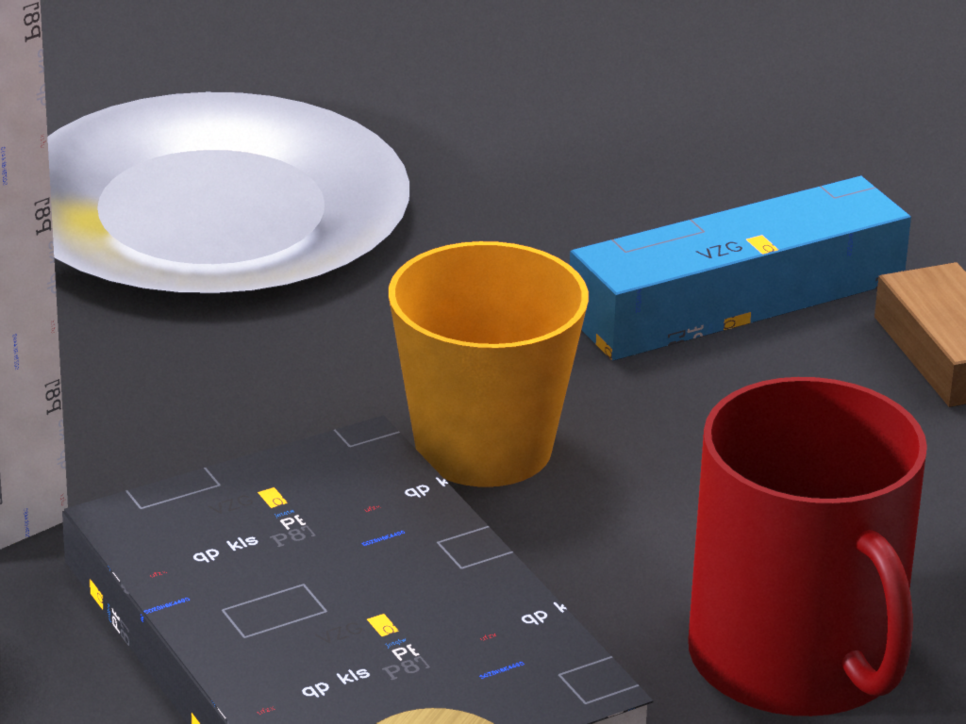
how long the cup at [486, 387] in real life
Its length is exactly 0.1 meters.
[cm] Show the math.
Physical size ≈ 10.0 cm (as stated)
Answer: 10.0 cm
